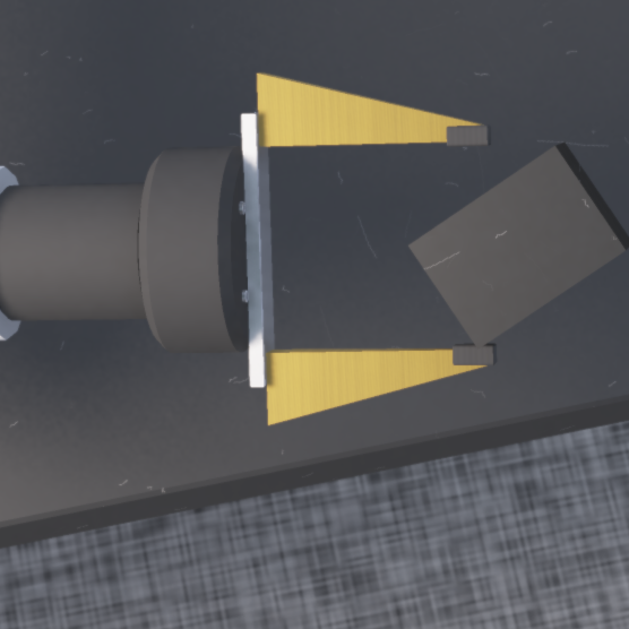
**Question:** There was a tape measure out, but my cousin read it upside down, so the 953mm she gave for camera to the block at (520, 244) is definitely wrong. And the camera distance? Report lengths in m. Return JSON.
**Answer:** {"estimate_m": 1.067}

